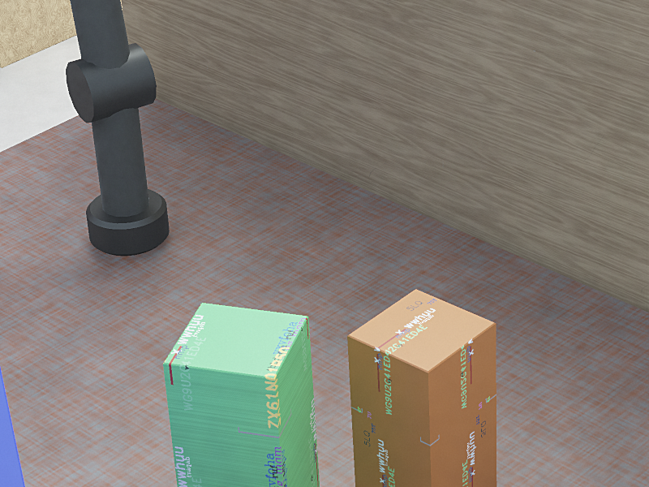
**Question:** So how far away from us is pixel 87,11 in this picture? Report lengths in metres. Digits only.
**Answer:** 1.64

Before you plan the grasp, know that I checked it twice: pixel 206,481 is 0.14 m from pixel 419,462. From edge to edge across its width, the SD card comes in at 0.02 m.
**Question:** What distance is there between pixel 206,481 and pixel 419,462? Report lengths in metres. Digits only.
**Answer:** 0.14

